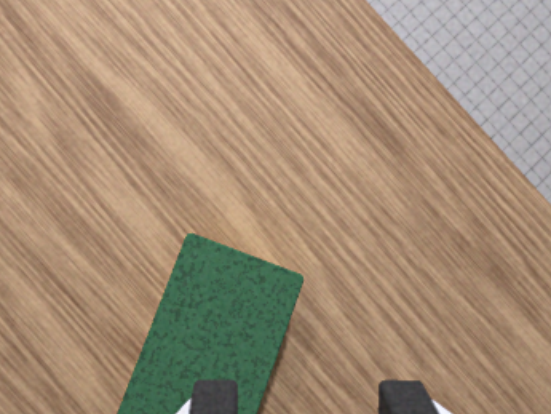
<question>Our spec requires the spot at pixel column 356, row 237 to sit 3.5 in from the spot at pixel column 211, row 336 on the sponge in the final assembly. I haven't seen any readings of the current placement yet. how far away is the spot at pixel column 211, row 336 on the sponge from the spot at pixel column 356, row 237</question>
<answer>They're about 4.6 in apart.</answer>
